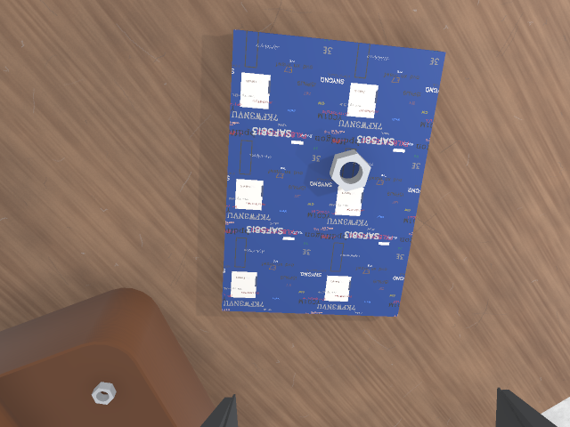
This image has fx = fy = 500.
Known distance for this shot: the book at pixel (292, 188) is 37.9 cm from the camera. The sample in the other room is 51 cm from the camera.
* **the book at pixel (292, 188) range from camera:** 37.9 cm
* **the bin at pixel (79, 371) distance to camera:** 44.2 cm
